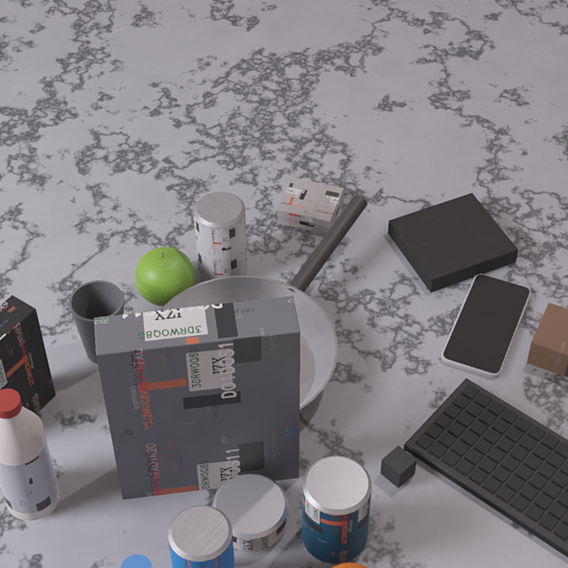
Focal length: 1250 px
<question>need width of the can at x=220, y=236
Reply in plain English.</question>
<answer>Just about 0.06 meters.</answer>
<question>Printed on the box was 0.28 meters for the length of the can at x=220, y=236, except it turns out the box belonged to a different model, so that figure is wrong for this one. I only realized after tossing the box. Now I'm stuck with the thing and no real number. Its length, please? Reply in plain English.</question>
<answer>0.11 meters end to end.</answer>
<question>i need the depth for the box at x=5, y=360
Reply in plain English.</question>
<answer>Around 1.41 meters.</answer>
